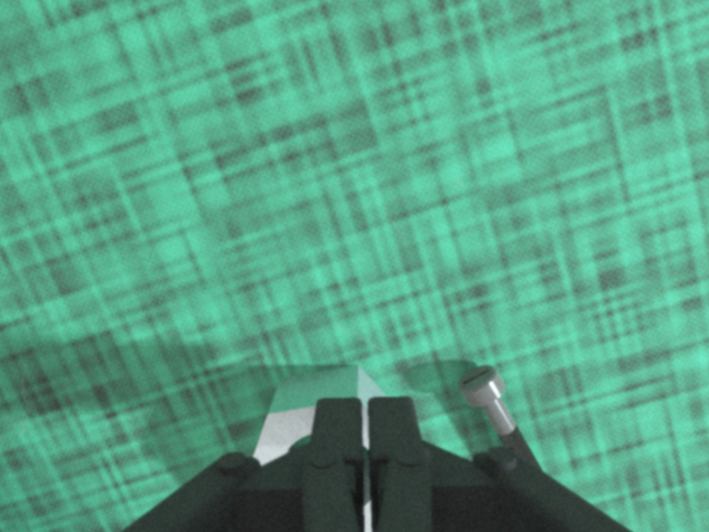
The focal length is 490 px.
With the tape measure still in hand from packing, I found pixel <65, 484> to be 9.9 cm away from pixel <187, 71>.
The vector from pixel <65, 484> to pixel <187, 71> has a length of 9.9 cm.
